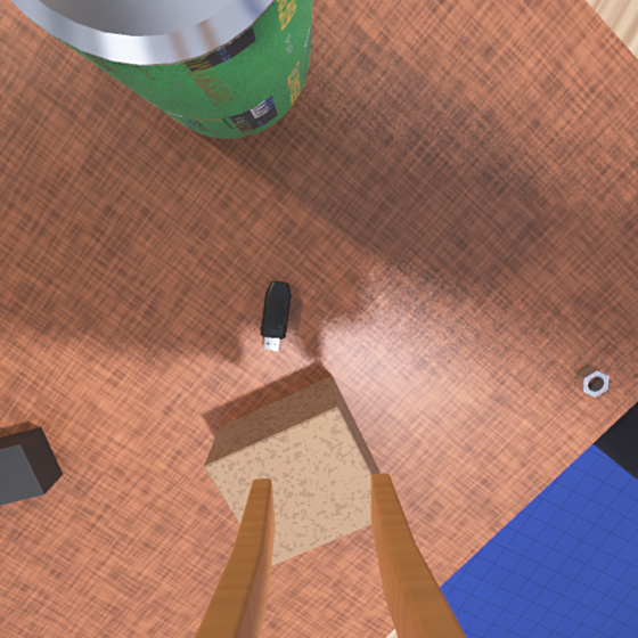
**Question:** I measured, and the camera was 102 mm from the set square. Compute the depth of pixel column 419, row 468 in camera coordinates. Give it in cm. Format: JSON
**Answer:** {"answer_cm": 24.2}

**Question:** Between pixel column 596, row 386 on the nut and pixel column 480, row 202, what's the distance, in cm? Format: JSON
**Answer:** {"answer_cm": 11.7}

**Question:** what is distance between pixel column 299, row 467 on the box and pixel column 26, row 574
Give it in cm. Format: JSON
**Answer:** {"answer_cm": 18.7}

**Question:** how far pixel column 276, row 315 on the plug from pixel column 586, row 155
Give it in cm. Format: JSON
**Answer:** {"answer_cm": 16.4}

